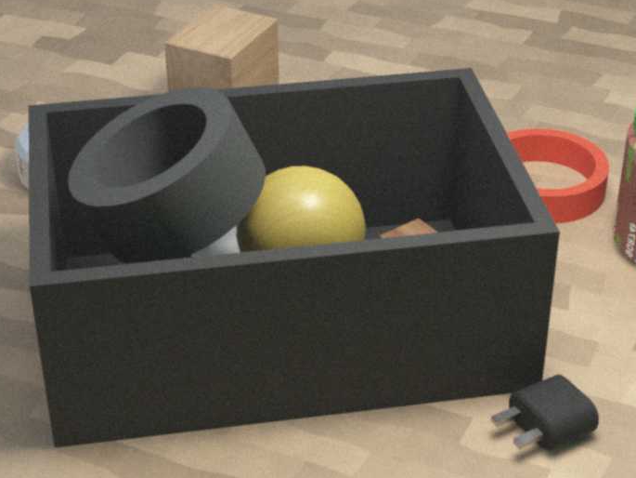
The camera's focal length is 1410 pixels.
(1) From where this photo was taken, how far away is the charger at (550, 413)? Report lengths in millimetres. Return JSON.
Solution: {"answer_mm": 824}
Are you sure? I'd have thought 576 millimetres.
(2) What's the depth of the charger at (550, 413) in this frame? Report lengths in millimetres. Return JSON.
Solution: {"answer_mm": 824}
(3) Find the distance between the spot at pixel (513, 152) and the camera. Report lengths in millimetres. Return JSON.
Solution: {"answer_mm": 878}
